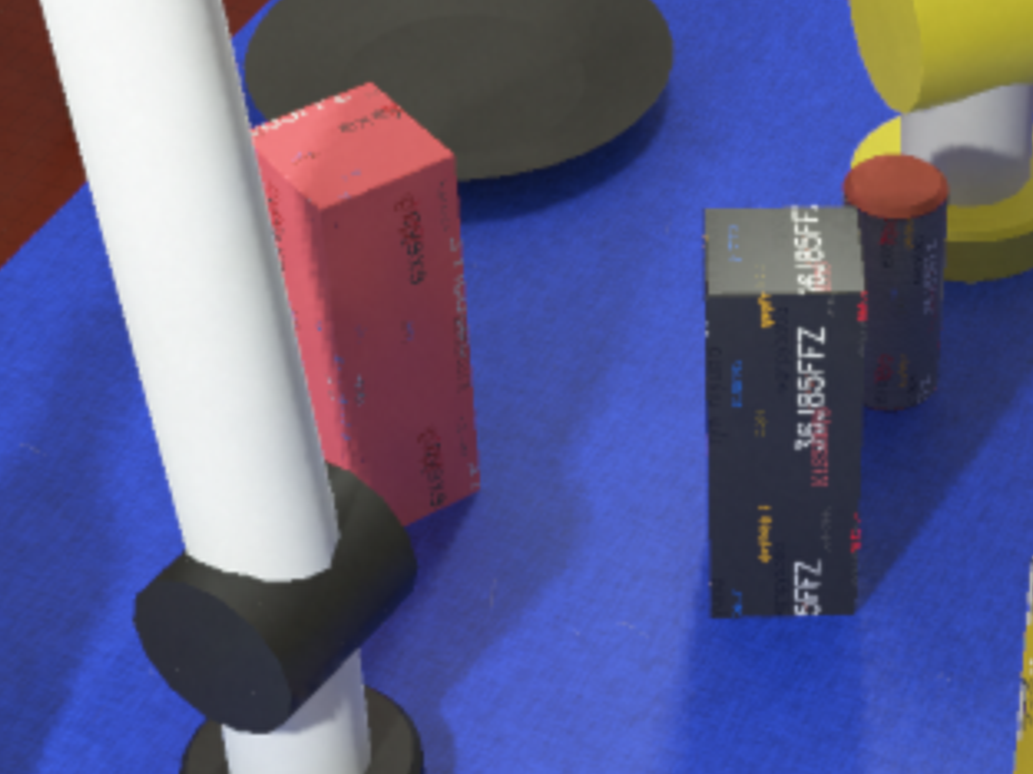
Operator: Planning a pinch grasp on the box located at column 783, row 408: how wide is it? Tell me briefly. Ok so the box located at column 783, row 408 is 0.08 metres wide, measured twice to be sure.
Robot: 0.08 metres wide.
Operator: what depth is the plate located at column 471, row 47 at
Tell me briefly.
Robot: 2.03 metres from the camera.
